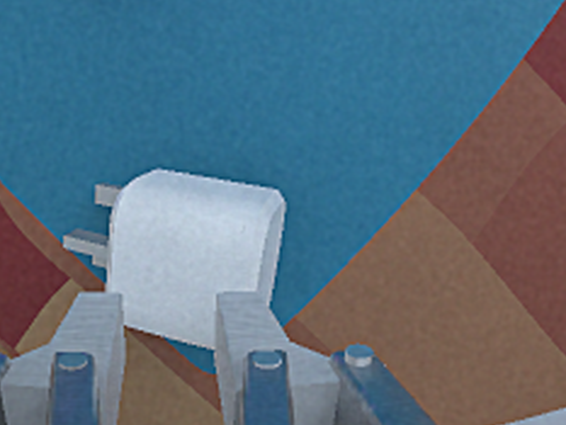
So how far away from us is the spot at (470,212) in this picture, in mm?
I'd say 160 mm.

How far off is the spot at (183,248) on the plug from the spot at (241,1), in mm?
The distance is about 78 mm.

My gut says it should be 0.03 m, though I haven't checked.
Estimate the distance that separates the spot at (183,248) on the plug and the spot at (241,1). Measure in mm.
Looks like 78 mm.

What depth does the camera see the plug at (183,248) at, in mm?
Roughly 135 mm.

